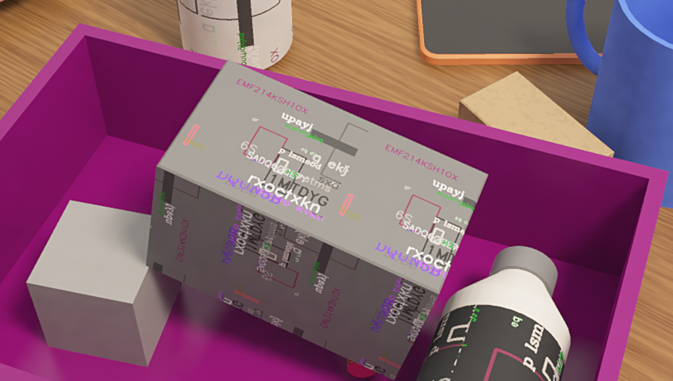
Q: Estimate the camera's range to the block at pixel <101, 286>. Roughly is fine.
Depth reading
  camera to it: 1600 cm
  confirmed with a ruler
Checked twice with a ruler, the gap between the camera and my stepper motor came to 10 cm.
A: 1600 cm can't be right. It looks like about 50 cm.
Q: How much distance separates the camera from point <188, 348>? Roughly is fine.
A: About 53 cm from the camera.
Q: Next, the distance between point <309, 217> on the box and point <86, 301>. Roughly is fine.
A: Estimated: 12 cm.
